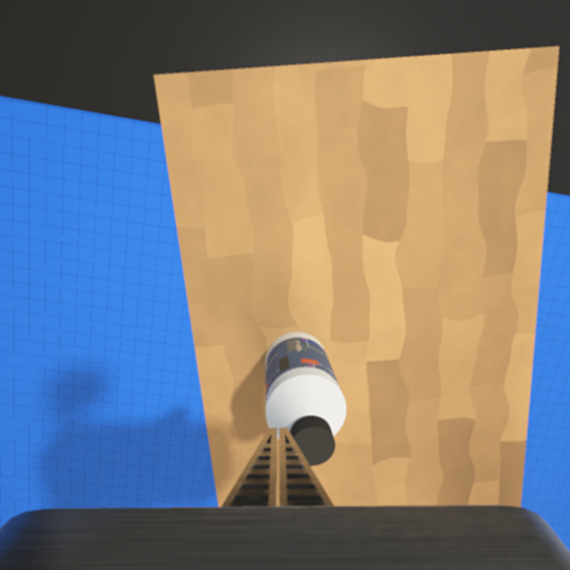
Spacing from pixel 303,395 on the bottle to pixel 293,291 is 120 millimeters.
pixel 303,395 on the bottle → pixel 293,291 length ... 120 millimeters
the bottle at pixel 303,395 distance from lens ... 266 millimeters
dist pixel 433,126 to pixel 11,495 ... 582 millimeters
